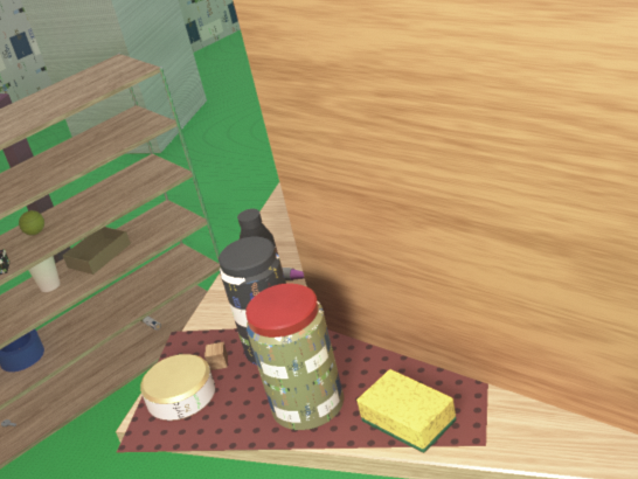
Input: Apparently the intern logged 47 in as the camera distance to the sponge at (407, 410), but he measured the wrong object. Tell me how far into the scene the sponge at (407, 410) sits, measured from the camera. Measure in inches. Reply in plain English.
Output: The camera sees the sponge at (407, 410) at a depth of 40.5 in.
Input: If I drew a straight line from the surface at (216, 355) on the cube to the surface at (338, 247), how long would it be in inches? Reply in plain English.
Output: From the surface at (216, 355) on the cube to the surface at (338, 247) it is 8.4 in.
